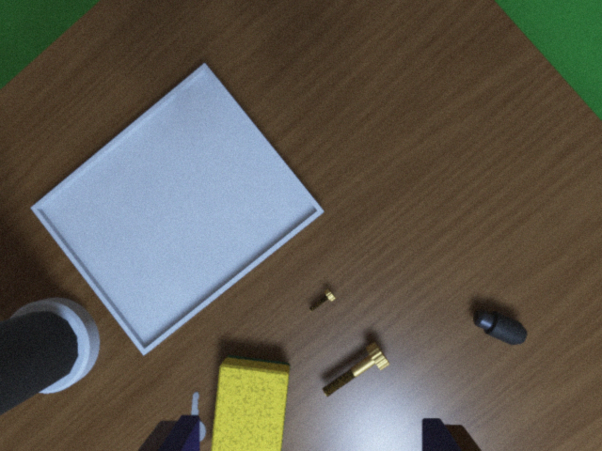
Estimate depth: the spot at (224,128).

15.2 inches

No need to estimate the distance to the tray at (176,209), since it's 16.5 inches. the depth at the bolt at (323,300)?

15.9 inches

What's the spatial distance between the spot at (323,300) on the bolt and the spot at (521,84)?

11.8 inches

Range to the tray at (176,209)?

16.5 inches

